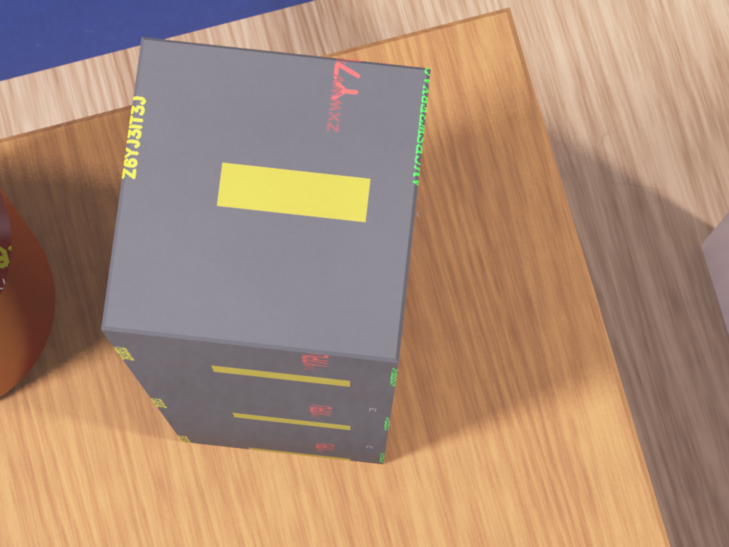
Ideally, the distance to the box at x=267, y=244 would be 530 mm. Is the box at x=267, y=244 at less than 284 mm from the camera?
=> no
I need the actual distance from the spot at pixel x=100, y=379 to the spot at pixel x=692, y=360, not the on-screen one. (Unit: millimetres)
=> ~739 mm
